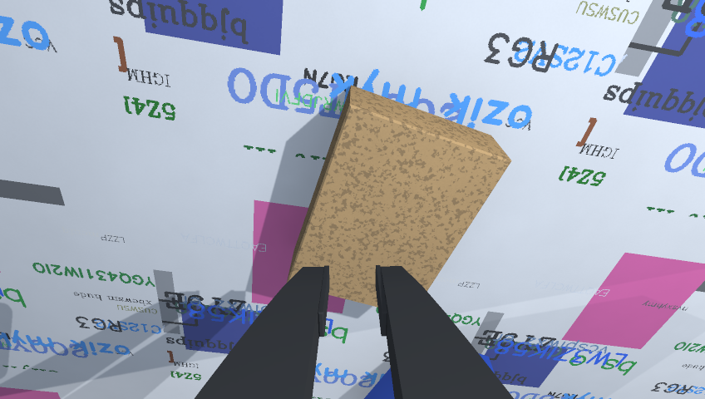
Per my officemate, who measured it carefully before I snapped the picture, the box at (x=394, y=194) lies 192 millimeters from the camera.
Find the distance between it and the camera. 192 millimeters
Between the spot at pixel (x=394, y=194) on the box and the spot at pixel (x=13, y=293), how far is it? approximately 309 millimeters
